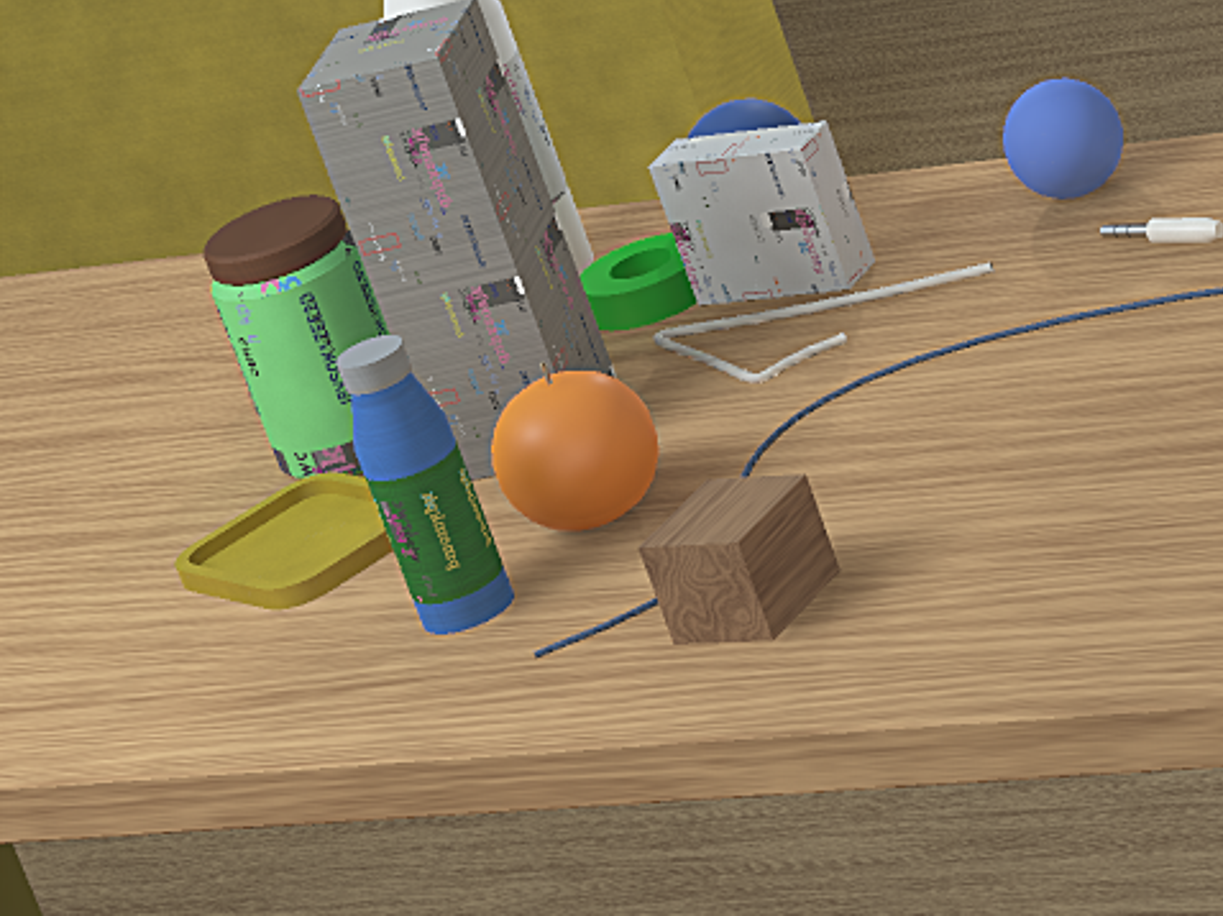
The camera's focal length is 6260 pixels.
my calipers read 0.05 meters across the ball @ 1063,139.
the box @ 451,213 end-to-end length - 0.16 meters.
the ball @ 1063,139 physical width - 0.05 meters.
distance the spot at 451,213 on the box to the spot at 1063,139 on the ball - 0.27 meters.
